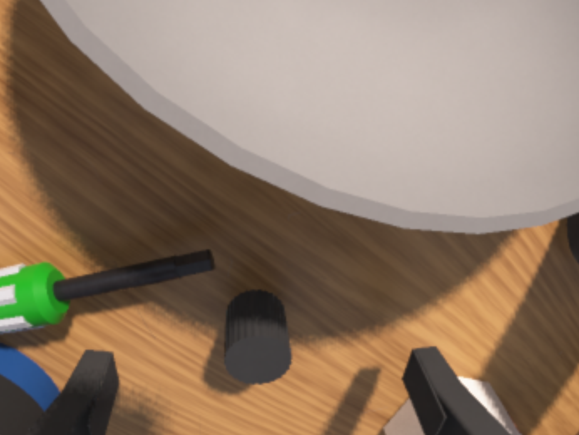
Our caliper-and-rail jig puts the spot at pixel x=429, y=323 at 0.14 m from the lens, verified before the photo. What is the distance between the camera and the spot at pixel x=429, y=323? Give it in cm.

Depth: 14 centimetres.

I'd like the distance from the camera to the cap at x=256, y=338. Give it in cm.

That's 10.6 centimetres.

